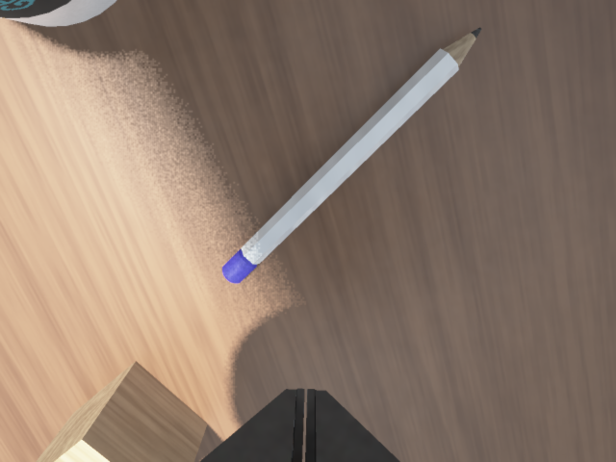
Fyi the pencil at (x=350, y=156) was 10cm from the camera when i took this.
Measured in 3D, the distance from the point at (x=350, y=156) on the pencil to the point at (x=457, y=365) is 7cm.
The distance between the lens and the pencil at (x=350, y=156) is 10cm.
